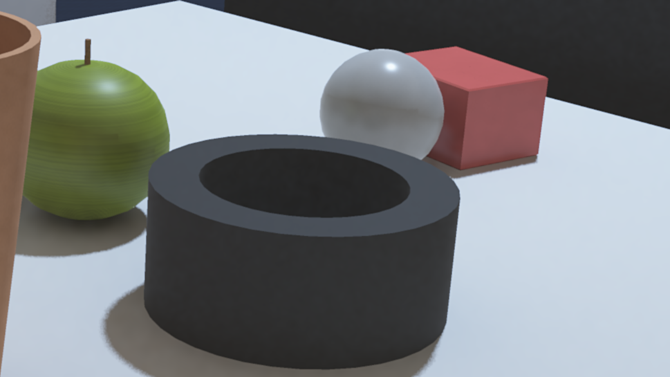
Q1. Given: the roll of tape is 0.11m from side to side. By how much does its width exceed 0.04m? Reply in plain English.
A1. That would be 0.07m.

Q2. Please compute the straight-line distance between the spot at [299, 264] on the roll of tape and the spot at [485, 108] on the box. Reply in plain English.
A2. Straight line: 0.255m.

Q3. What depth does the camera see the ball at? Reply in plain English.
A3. Depth: 0.732m.

